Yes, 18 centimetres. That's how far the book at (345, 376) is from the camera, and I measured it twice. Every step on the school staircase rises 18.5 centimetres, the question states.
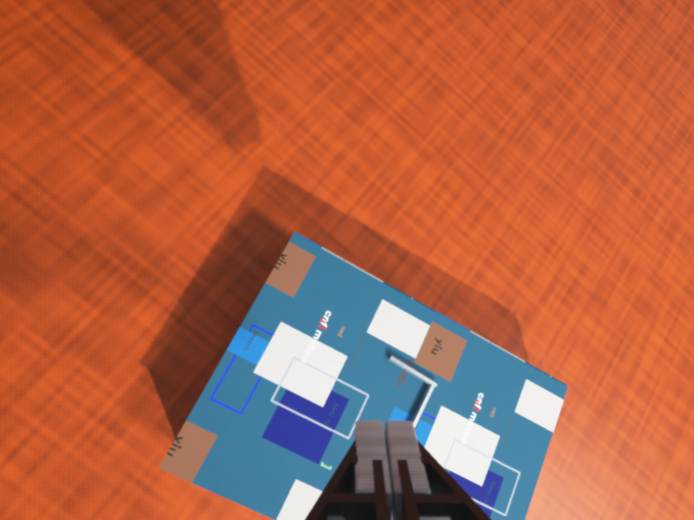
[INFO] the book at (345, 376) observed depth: 18 centimetres.
